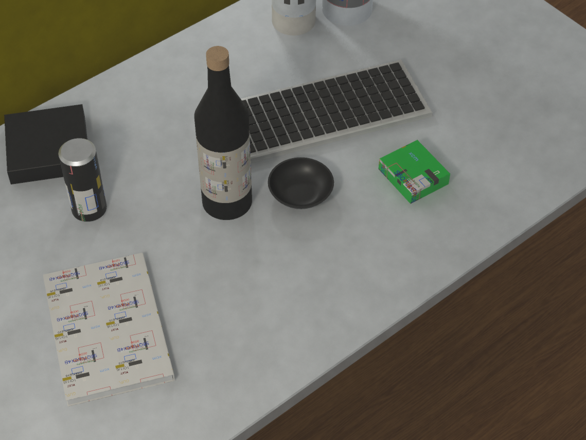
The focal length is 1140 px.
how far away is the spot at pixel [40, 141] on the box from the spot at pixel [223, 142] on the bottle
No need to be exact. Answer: 0.4 metres
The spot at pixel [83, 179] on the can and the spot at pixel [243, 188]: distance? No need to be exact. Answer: 0.2 metres
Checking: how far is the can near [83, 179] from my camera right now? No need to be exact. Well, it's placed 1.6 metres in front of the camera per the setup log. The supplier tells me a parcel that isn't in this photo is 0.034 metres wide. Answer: 1.6 metres
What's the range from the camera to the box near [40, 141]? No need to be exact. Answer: 1.7 metres
